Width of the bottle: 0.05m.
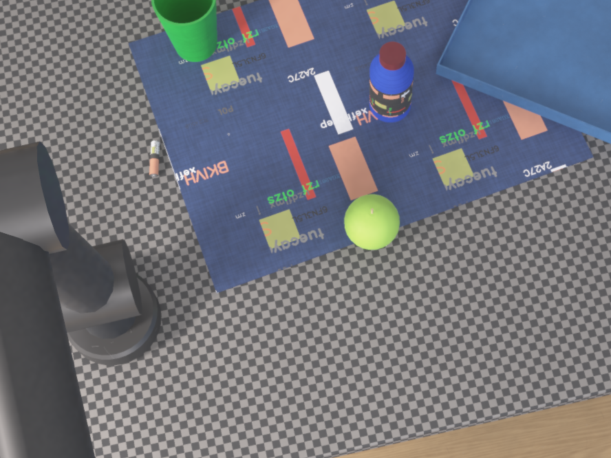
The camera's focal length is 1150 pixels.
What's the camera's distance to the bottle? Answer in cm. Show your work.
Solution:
Physical size ≈ 5.0 cm (from the question)
Endpoints: (369, 82), (412, 82)
Size in the image = 412 − 369 = 43 px
Depth = focal length × physical size / size in the image = 1150 × 5.0 / 43 = 133.7 cm
